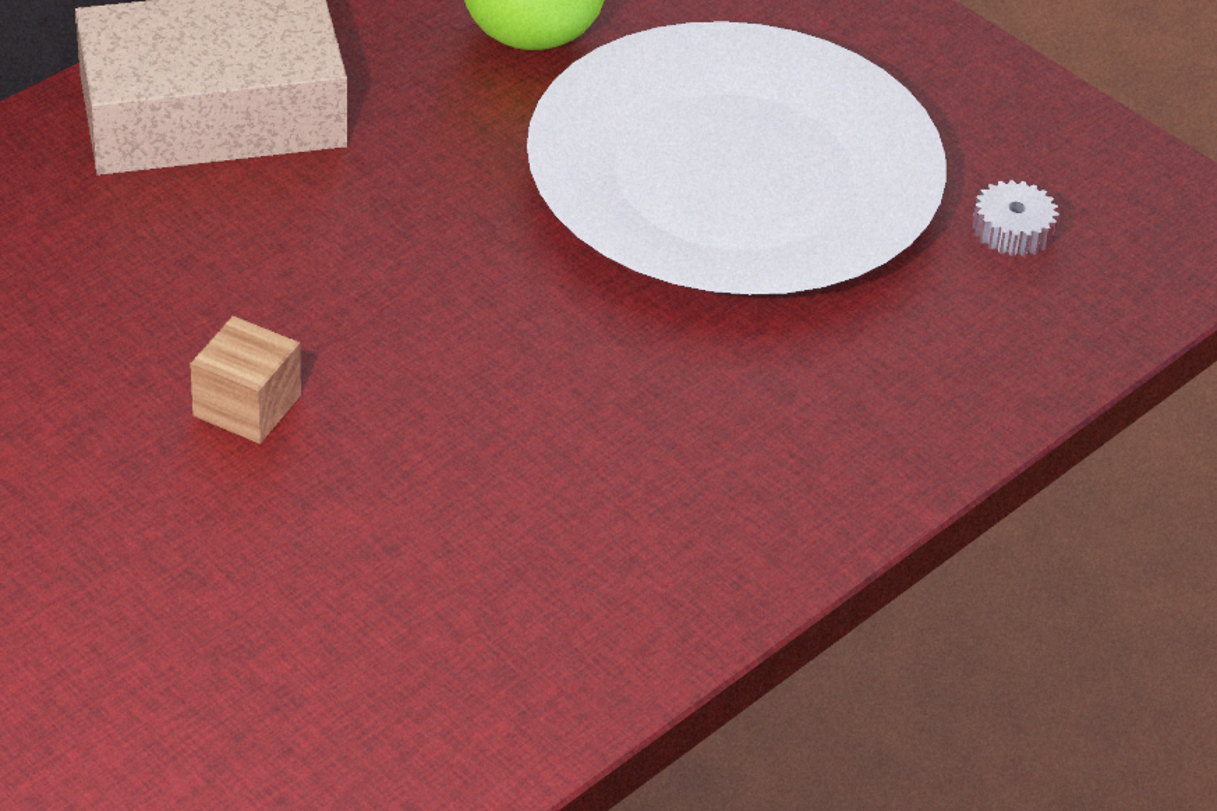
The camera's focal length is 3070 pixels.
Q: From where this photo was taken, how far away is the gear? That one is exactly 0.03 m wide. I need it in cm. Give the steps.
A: Physical span ~ 3.0 cm (your figure)
Opposite edges: (975, 211), (1055, 225)
Apparent span = sqrt((1055 - 975)**2 + (225 - 211)**2) = 81 px
Depth = focal length * physical span / apparent span = 3070 * 3.0 / 81 = 113.7 cm
